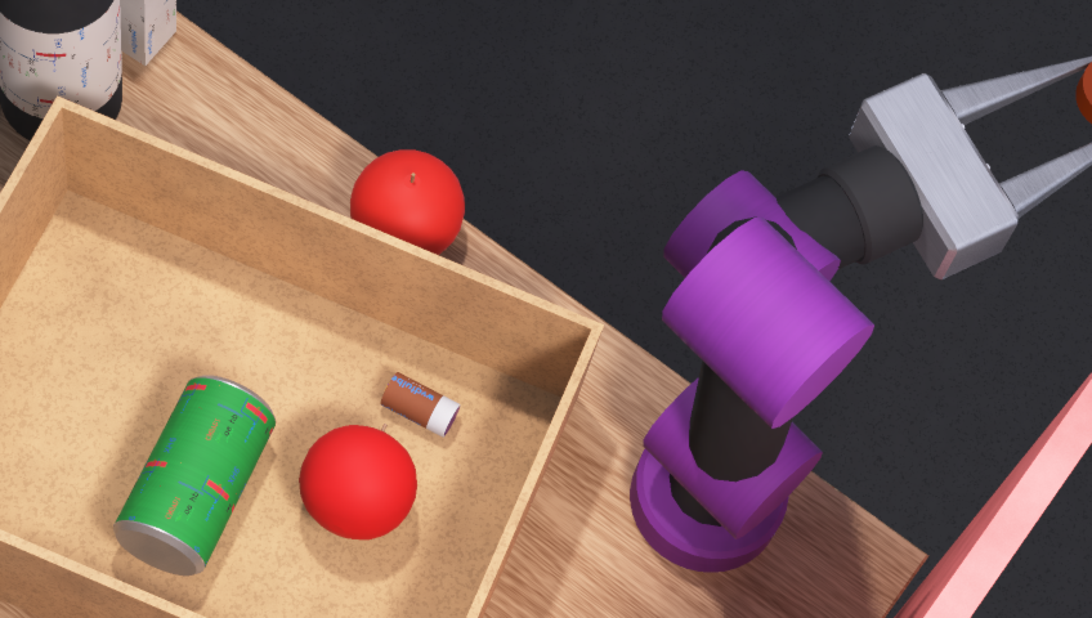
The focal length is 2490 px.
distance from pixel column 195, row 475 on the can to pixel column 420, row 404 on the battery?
0.17m
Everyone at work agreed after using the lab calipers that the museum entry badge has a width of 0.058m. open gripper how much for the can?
0.06m
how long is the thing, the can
0.13m
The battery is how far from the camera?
1.72m
